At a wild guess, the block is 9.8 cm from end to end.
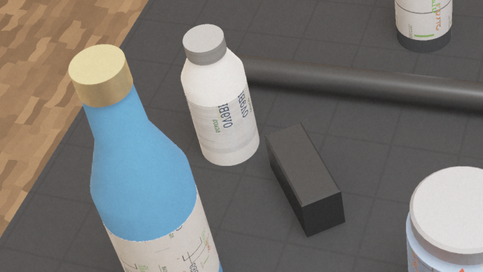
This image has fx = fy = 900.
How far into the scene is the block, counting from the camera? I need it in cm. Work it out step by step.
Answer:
True size ~ 8.2 cm
Edge pixels: (280, 130), (330, 227)
Size in the image = sqrt((330 - 280)**2 + (227 - 130)**2) = 109 px
Depth = focal length * true size / size in the image = 900 * 8.2 / 109 = 67.7 cm
